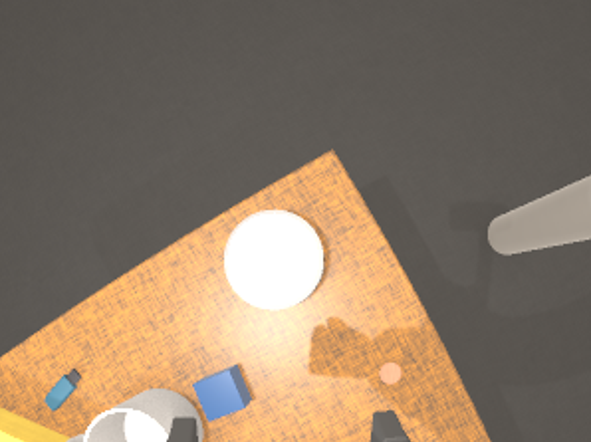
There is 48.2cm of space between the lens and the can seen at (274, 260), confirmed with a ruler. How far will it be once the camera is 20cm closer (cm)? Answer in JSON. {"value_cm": 28.2}
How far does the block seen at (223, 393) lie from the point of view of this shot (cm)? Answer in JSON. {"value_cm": 46.9}
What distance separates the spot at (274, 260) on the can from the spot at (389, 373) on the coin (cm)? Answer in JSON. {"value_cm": 16.3}
